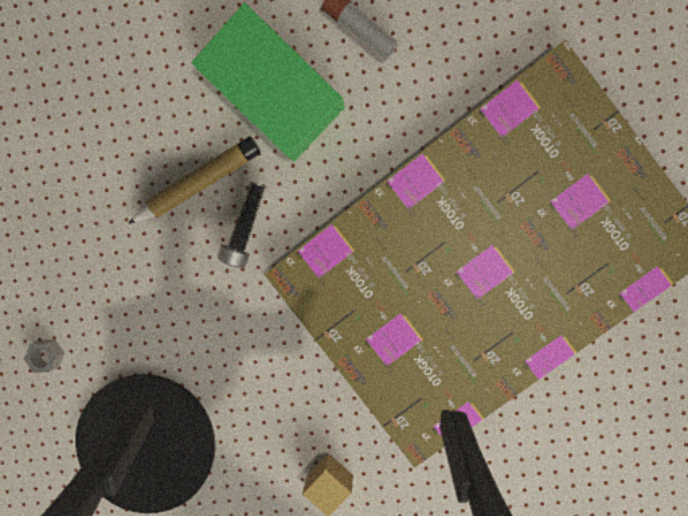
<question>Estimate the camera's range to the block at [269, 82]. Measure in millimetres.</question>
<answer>284</answer>
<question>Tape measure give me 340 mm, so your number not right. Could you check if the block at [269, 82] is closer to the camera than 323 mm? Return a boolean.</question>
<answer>False</answer>
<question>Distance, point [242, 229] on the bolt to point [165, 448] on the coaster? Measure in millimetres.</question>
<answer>190</answer>
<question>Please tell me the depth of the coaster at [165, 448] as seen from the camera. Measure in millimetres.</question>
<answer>392</answer>
